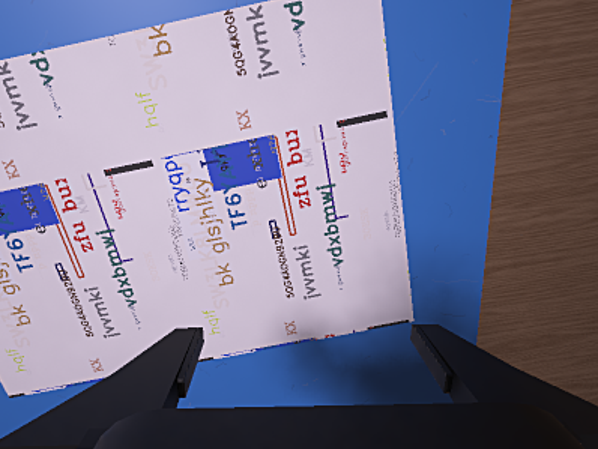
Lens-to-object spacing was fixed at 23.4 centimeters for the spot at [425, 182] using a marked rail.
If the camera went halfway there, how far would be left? It works out to 11.7 centimeters.
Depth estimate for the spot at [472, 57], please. It's 21.6 centimeters away.
